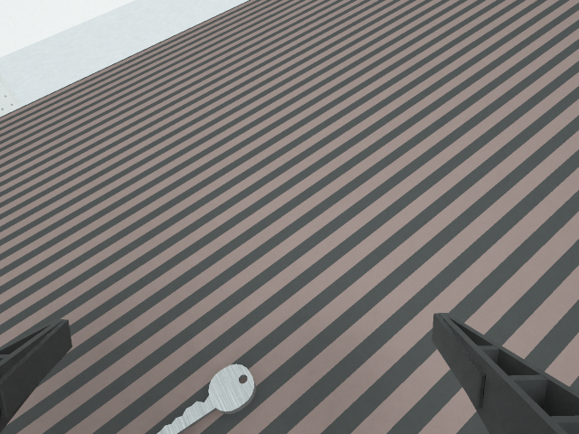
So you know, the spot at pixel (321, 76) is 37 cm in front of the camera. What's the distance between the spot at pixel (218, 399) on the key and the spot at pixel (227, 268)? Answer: I get 7.4 cm.
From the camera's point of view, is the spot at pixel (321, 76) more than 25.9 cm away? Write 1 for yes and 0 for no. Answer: 1
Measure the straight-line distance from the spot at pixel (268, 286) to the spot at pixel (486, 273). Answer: Straight line: 10.6 cm.
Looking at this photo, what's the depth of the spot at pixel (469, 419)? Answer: Depth: 15.6 cm.
